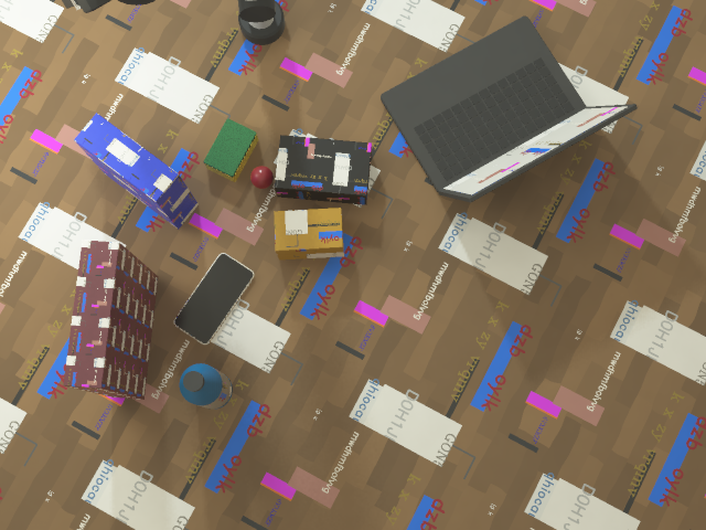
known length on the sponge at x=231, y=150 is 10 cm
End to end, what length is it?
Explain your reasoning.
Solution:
True size ≈ 10.0 cm (given)
Answer: 10.0 cm
